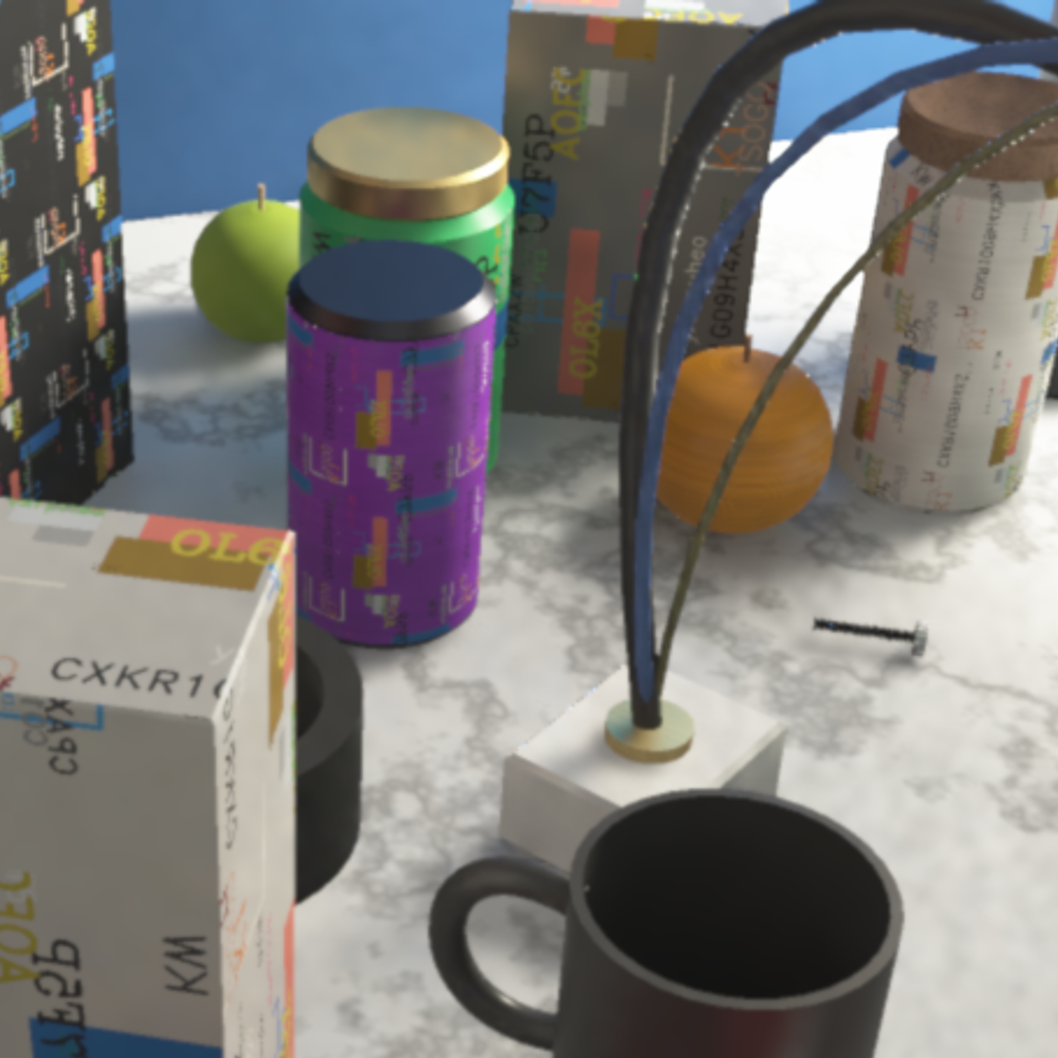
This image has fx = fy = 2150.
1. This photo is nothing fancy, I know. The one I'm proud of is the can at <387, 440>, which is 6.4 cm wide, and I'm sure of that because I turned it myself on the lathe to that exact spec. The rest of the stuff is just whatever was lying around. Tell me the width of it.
6.4 cm
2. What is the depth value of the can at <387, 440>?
67 cm
